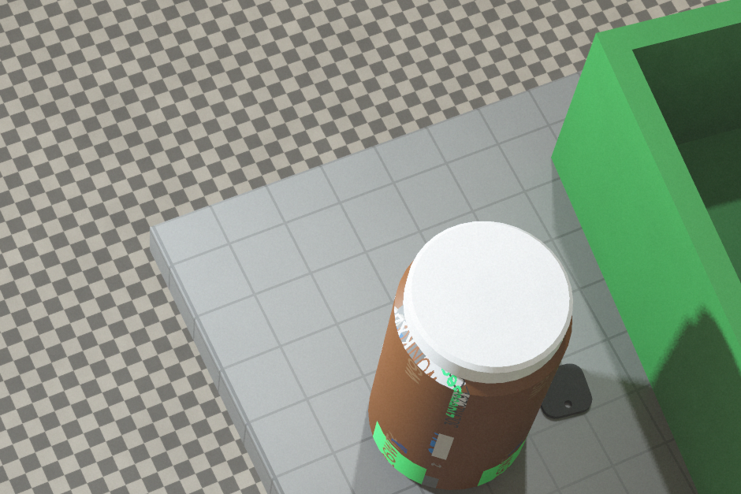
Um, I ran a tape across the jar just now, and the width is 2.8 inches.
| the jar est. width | 2.8 inches |
